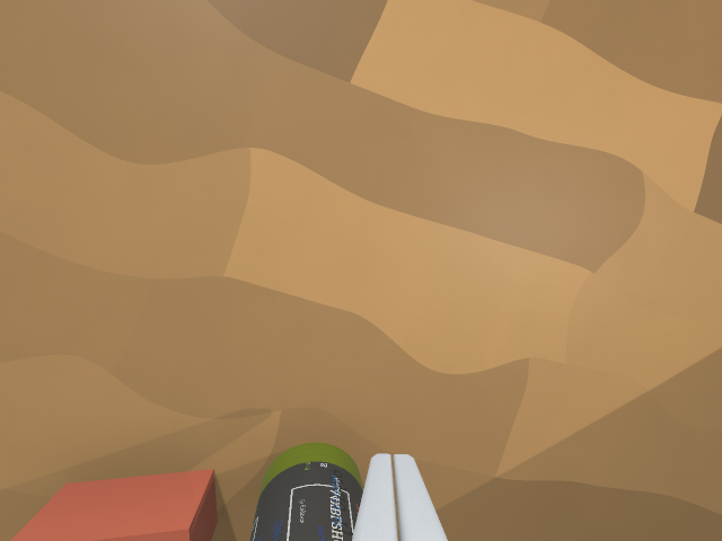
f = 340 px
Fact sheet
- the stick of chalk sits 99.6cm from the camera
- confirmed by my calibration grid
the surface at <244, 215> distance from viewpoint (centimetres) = 16
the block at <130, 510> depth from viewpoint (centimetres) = 14.8
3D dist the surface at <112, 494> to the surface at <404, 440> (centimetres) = 14.3
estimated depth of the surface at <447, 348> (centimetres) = 18.3
